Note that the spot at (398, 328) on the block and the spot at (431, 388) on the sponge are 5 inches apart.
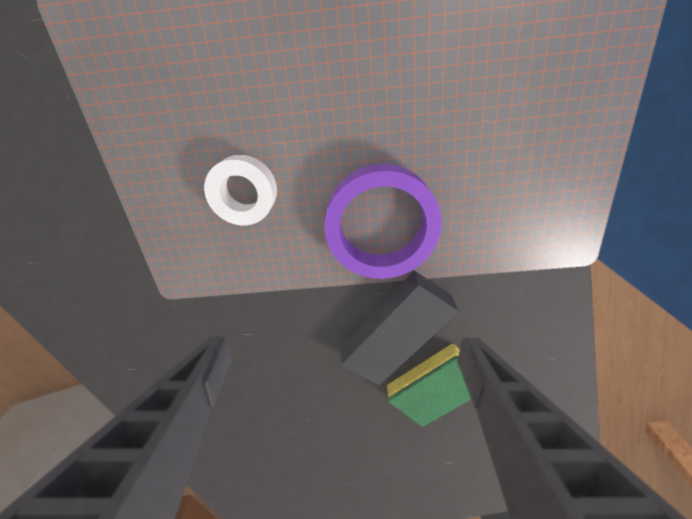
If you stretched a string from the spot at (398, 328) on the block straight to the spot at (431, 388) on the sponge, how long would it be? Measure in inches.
5
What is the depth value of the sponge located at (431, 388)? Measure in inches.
19.8
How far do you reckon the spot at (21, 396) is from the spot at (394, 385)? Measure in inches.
94.3
